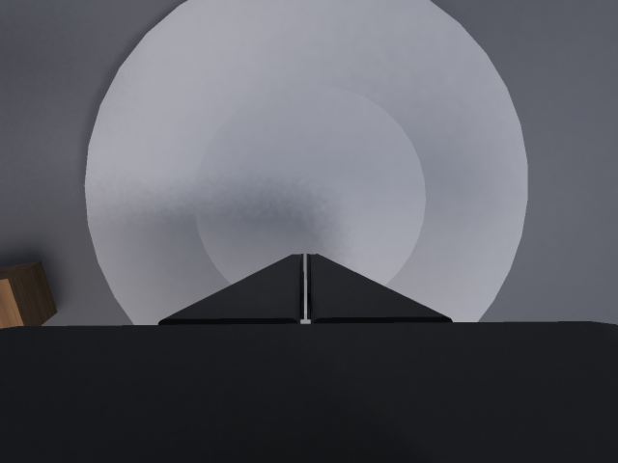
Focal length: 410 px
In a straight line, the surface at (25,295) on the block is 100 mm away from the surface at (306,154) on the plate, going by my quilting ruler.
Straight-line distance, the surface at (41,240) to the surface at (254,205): 73 mm.
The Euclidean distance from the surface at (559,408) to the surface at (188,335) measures 46 mm.
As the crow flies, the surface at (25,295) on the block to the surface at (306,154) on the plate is 100 mm.
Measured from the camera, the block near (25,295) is 129 mm away.
